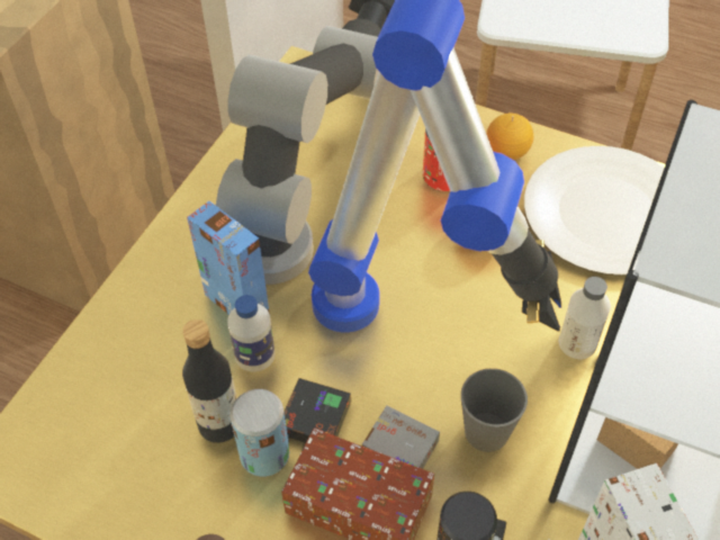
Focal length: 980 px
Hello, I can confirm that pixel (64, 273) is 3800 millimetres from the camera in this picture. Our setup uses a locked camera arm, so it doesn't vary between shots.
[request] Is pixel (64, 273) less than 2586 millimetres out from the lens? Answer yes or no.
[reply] no
